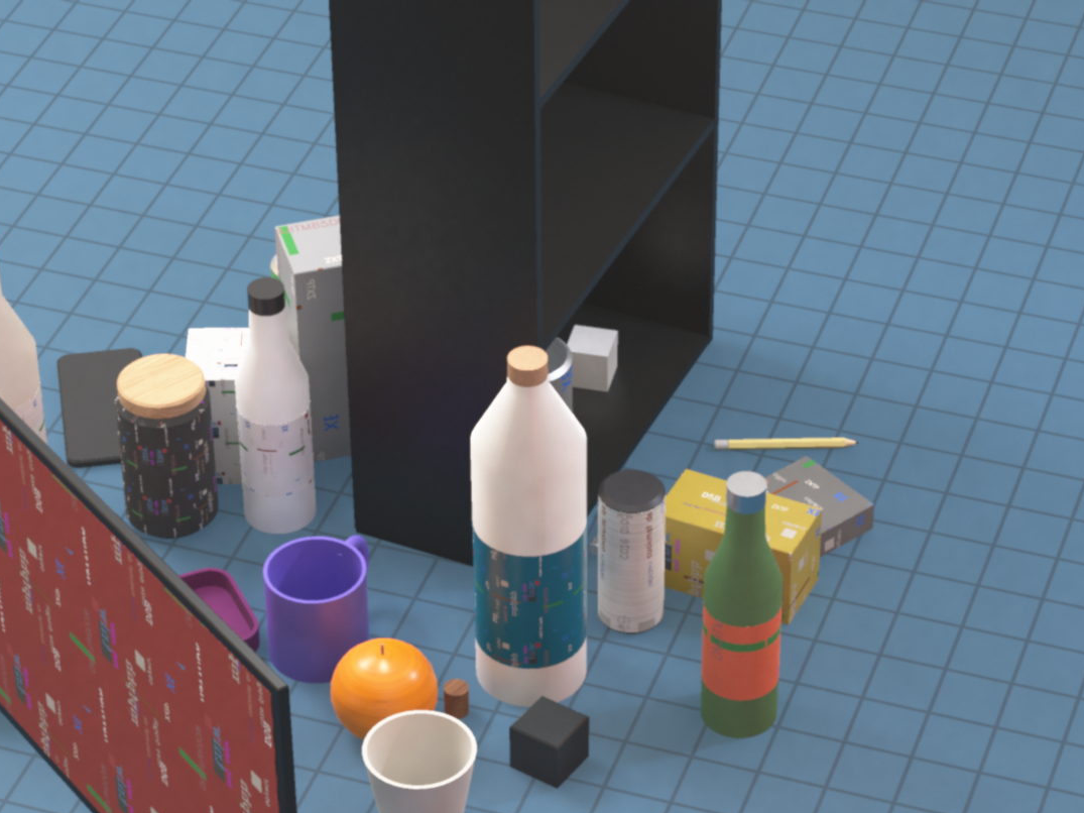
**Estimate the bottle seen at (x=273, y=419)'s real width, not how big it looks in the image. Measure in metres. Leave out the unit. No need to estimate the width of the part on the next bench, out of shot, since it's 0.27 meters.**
0.06

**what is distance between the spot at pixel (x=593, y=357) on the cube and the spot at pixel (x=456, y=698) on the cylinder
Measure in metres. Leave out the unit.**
0.43

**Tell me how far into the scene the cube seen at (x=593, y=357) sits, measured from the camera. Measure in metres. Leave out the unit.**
3.24

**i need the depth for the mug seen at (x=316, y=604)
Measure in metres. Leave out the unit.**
2.93

